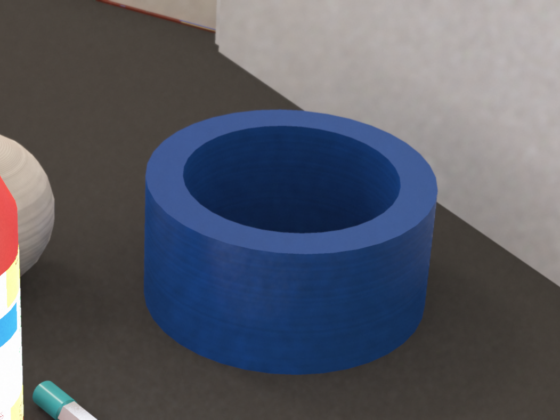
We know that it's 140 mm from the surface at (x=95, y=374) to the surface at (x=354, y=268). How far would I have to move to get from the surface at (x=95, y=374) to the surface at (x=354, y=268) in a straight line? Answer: 140 mm
